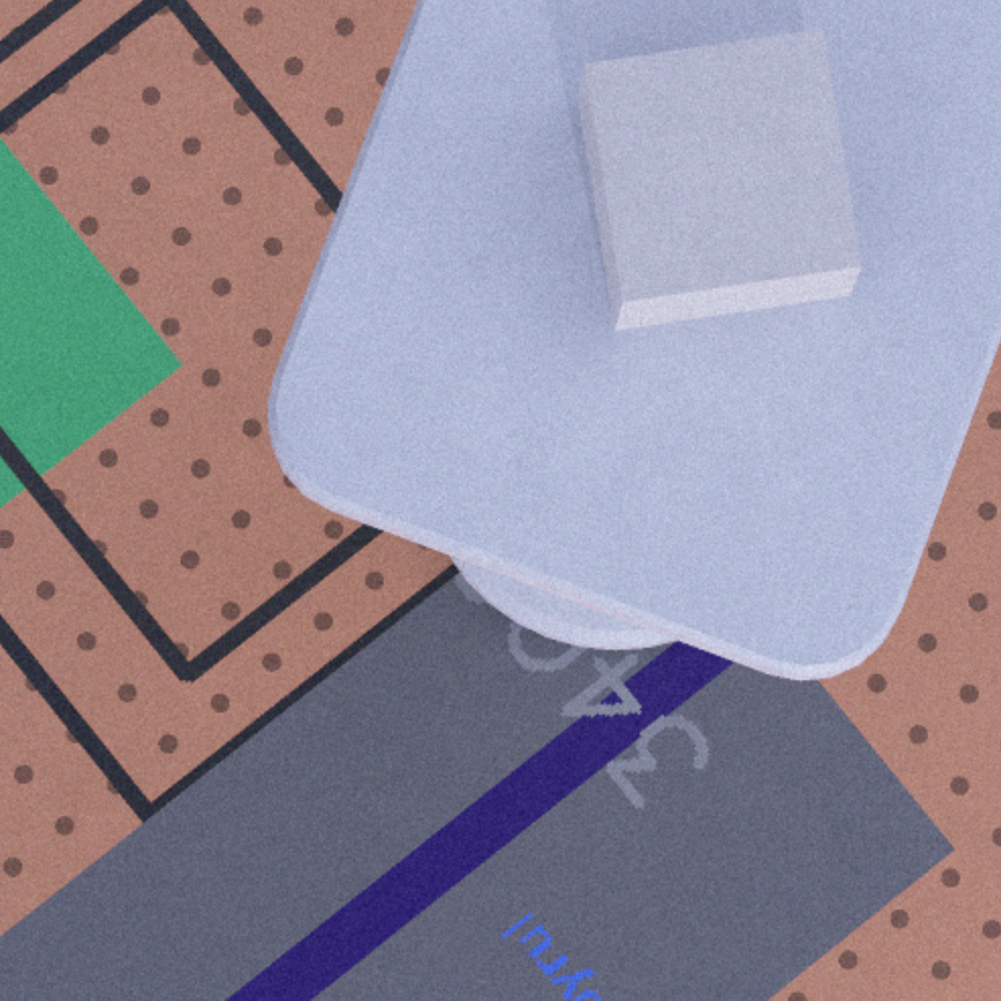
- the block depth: 97.1 cm
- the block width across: 3 cm
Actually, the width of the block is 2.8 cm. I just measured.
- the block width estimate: 2.8 cm
